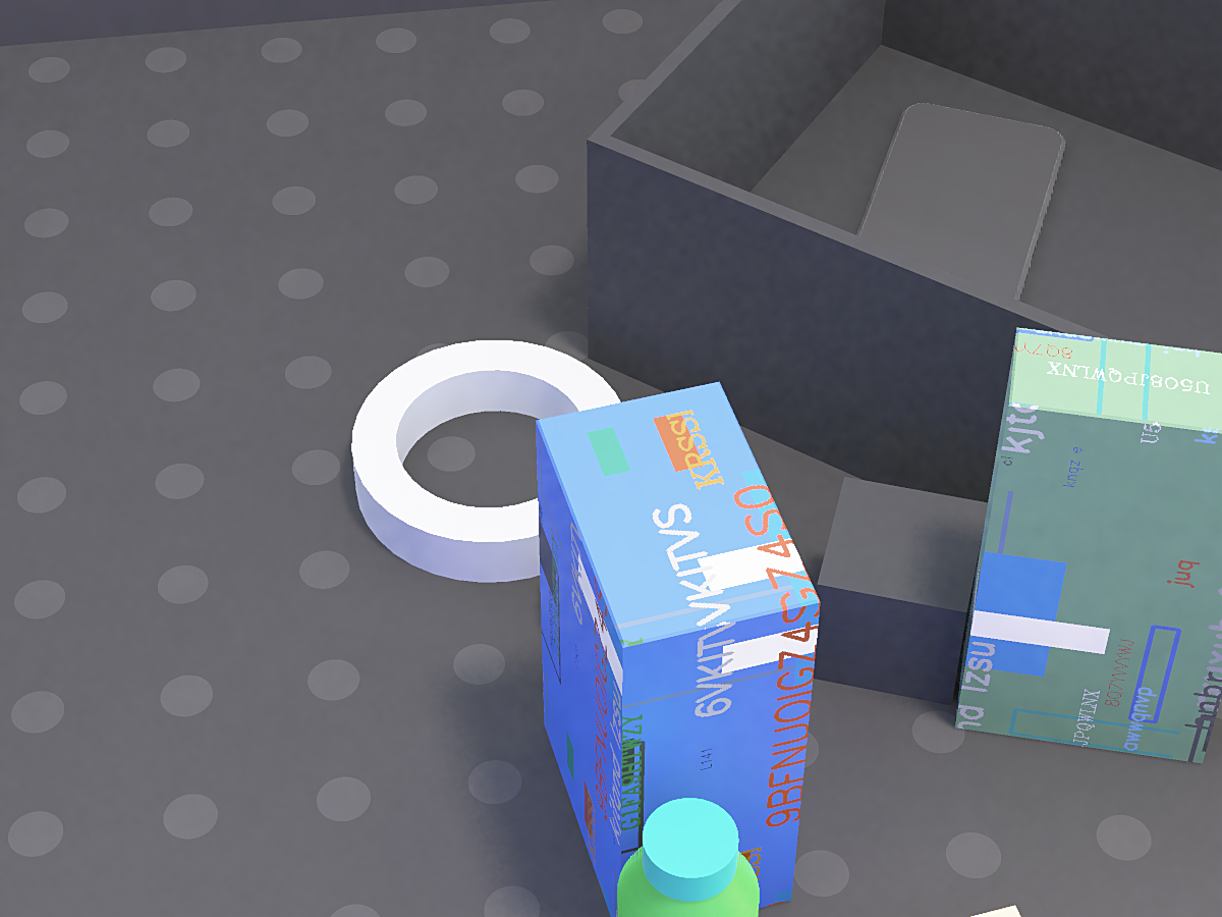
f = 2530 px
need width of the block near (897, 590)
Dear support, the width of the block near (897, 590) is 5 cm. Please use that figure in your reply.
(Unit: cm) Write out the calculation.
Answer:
Physical size = 5.0 cm (given)
No estimate is needed, so the answer is 5.0 cm.
